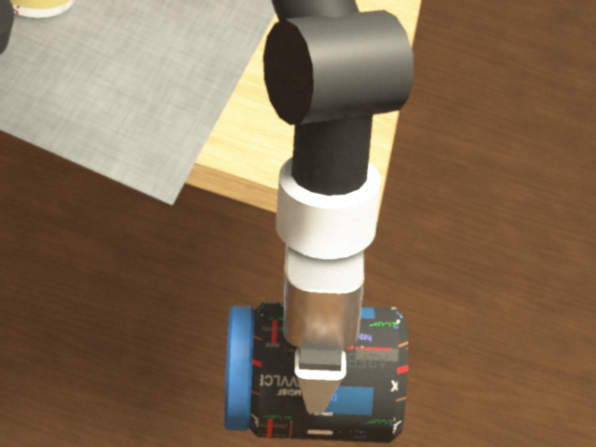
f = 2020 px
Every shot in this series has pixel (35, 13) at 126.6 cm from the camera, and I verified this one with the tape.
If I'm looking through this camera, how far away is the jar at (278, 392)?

Approximately 87.3 cm.

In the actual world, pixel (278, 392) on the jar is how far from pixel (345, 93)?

Approximately 15.4 cm.

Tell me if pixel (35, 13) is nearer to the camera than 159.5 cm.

Yep.

